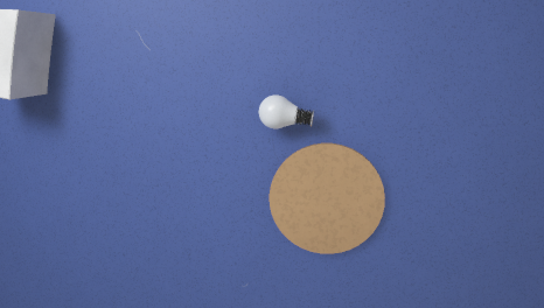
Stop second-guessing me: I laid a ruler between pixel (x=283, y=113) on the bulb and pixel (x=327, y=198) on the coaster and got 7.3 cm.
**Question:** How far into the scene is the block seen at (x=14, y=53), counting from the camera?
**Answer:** 28.5 cm

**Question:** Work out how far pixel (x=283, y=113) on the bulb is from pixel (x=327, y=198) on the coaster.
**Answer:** 7.3 cm

